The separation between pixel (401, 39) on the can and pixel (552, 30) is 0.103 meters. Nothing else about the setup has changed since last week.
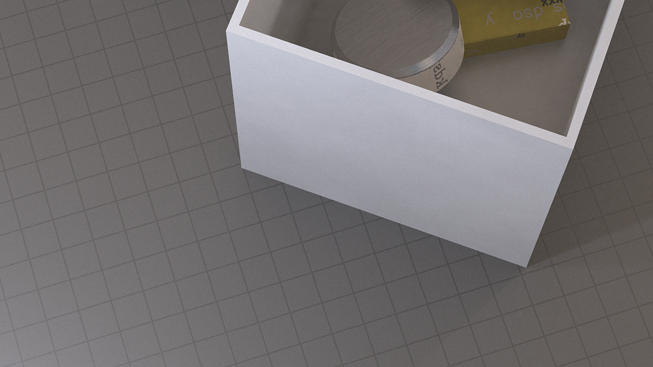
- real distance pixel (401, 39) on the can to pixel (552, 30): 0.103 meters
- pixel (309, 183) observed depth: 1.006 meters
